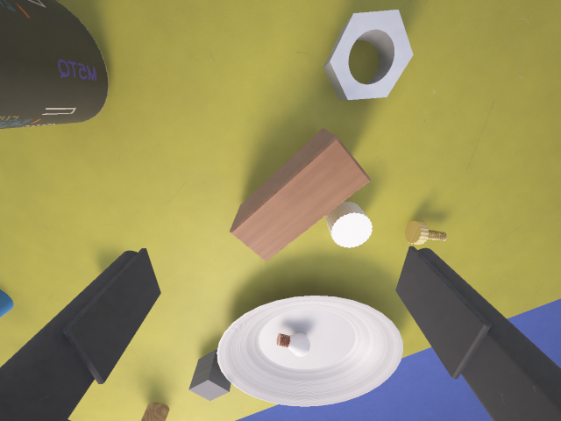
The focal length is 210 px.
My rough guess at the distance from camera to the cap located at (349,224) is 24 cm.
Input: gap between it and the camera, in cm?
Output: 15.9
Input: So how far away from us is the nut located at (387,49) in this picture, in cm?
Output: 11.8
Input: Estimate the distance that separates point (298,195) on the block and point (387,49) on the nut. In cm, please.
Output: 9.5
